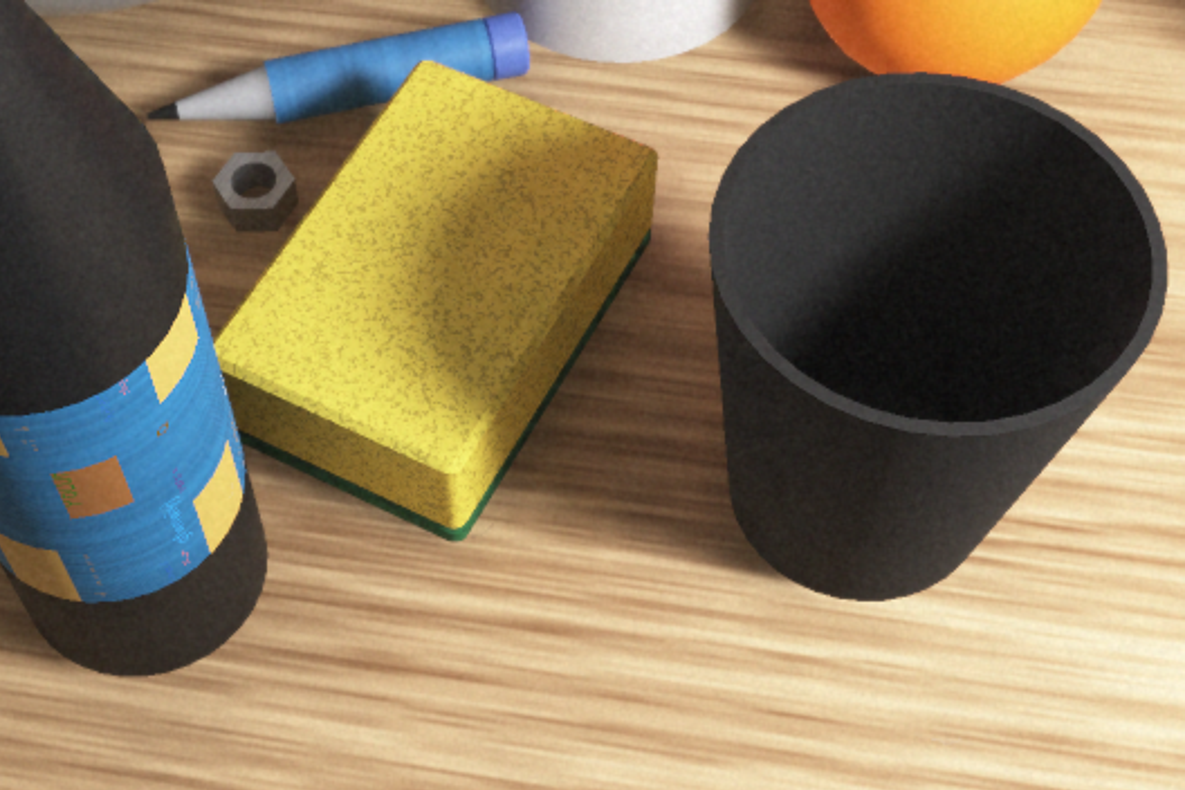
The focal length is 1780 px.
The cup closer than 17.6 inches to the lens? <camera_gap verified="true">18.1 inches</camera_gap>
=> No.
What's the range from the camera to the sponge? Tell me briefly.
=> 18.1 inches from the camera.
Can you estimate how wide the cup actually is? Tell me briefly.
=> 4.7 inches wide.
